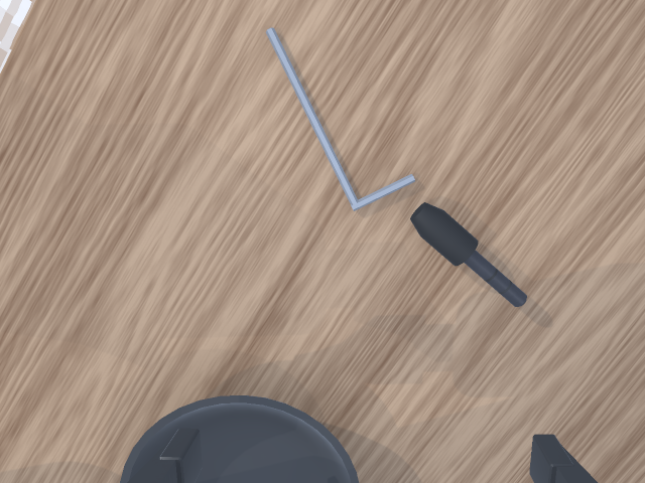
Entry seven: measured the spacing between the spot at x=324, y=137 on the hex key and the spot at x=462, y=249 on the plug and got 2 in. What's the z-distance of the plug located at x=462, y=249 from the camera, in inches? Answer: That's 4.9 in.
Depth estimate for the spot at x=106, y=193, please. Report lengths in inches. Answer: It's 5.4 in away.
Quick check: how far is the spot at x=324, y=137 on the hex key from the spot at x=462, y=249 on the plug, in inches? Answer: Straight line: 2 in.
